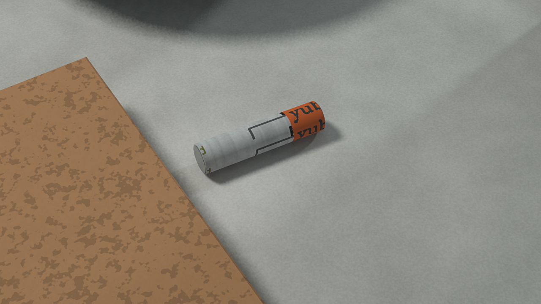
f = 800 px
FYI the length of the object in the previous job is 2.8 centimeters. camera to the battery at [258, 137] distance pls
The battery at [258, 137] sits about 25.9 centimeters away.
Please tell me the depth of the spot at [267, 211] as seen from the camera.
The spot at [267, 211] sits about 25.1 centimeters away.
